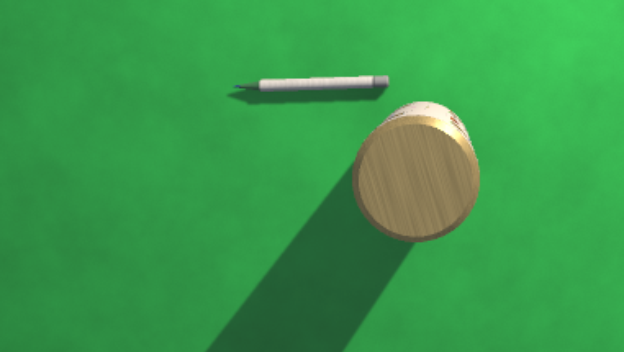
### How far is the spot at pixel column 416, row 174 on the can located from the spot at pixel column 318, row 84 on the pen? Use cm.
14.1cm

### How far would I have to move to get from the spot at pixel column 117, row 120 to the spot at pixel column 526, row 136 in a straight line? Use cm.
29.1cm

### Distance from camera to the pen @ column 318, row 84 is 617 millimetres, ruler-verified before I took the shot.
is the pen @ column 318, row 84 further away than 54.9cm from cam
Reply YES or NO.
YES

